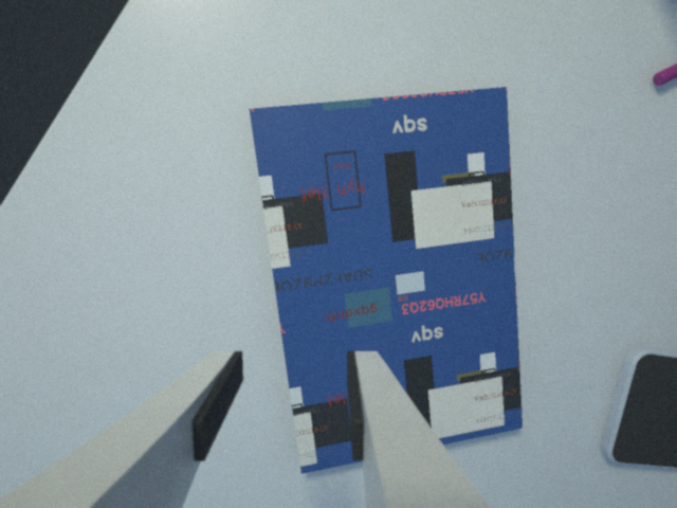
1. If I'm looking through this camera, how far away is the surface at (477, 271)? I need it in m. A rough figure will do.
0.21 meters
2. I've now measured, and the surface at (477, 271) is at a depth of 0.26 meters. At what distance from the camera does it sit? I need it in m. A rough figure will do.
0.26 meters
